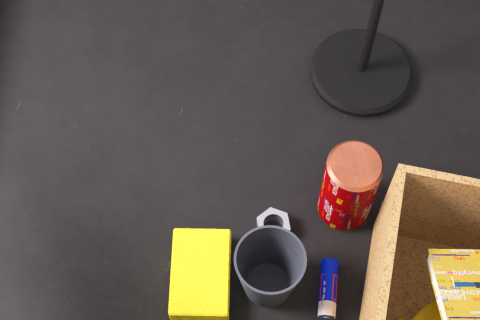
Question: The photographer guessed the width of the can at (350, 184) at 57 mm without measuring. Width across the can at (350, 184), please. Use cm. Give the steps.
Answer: Depth ~ 89.2 cm
Edge pixels: (323, 175), (375, 195)
Apparent size = sqrt((375 - 323)**2 + (195 - 175)**2) = 56 px
Focal length ~ 780 px
True size = depth * apparent size / focal length = 89.2 * 56 / 780 = 6.4 cm
